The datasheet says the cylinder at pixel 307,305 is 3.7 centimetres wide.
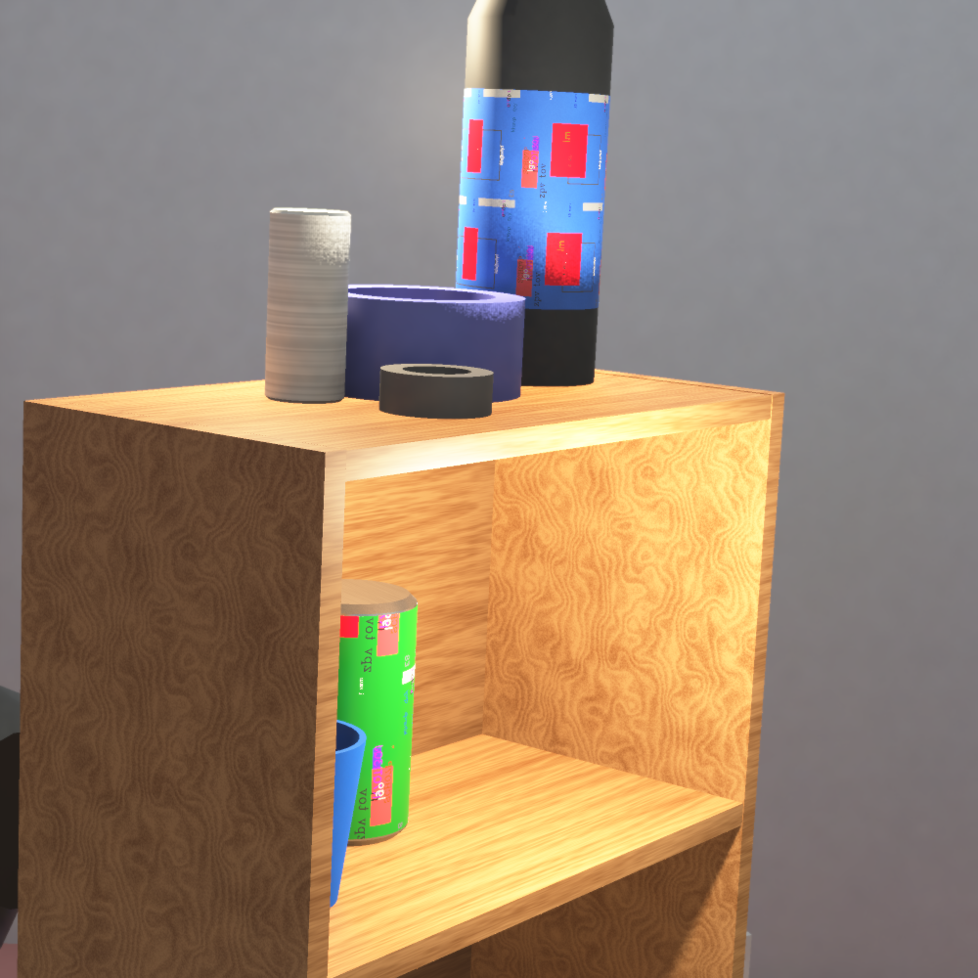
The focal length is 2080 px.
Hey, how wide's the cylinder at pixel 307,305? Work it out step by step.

Real span = 3.7 cm (your figure)
Answer: 3.7 cm
